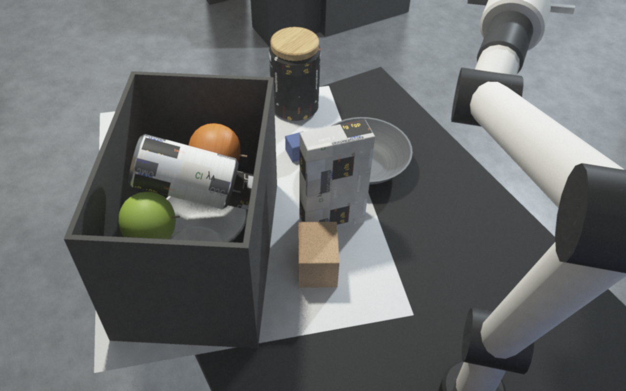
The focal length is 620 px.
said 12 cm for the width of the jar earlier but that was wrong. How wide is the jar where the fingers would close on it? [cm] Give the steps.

Distance from the camera ≈ 107.8 cm
Edges: (270, 74), (319, 74)
Size in the image = 319 - 270 = 49 px
True size = distance from the camera × size in the image / focal length = 107.8 × 49 / 620 = 8.5 cm
